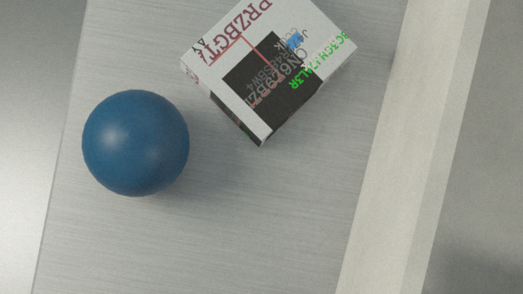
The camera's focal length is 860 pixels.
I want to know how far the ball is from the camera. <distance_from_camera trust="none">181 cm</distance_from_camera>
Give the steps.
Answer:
Real size ≈ 6.5 cm
Opposite edges: (81, 143), (189, 143)
Size in pixels = 189 − 81 = 108 px
Depth = focal length × real size / size in pixels = 860 × 6.5 / 108 = 51.8 cm
